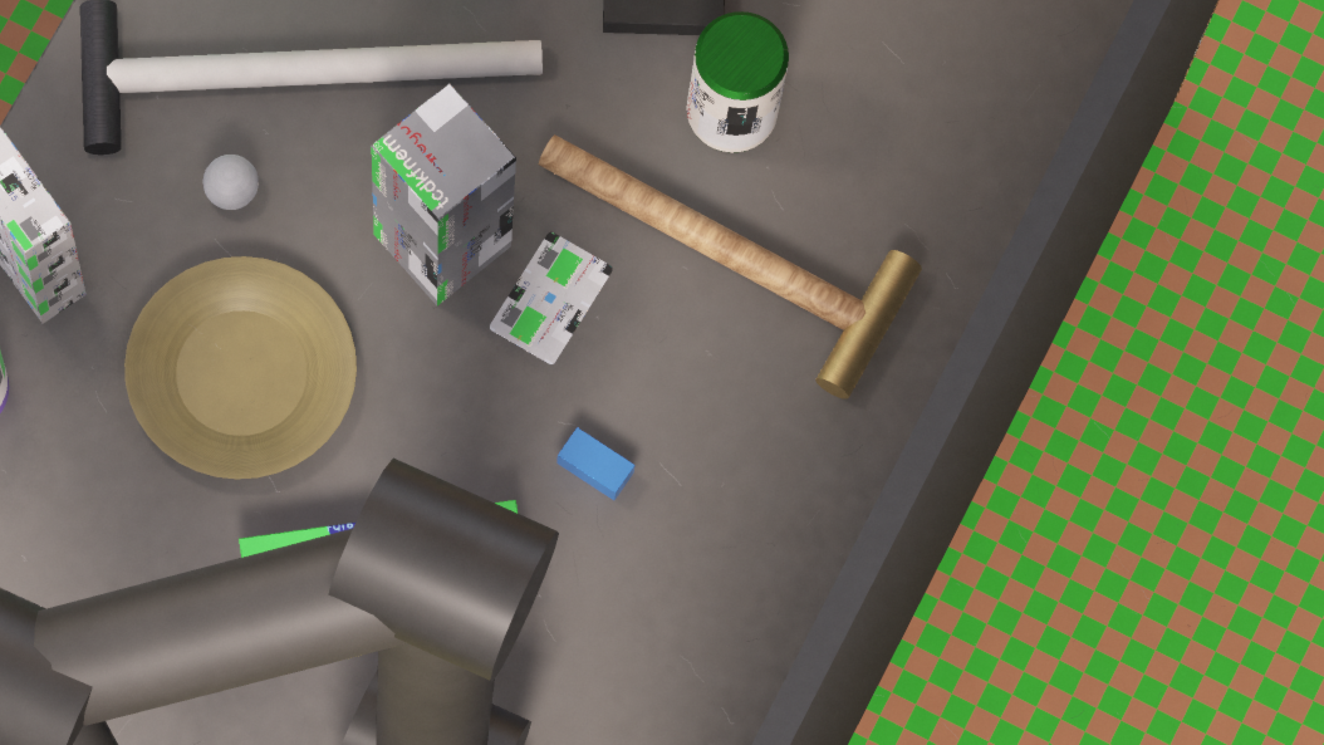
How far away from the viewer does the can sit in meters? 3.46 m
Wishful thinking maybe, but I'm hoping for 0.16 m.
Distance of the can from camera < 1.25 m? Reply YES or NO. NO
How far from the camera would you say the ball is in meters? 3.52 m
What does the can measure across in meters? 0.06 m
